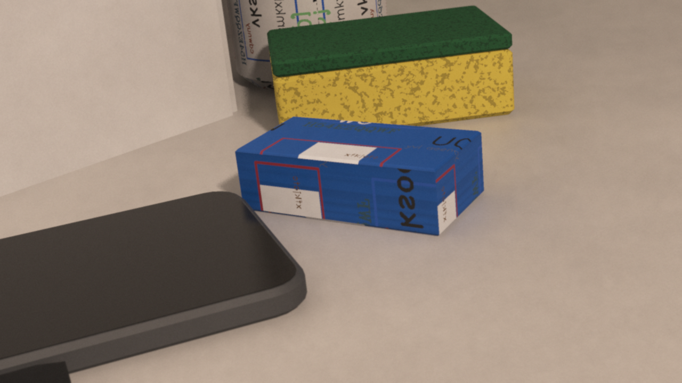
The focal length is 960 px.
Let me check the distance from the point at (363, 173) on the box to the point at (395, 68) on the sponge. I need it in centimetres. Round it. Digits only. 9
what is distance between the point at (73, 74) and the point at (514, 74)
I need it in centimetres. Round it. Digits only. 19
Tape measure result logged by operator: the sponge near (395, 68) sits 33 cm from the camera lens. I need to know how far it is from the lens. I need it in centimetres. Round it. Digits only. 33
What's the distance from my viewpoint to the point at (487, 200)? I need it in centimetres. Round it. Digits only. 27
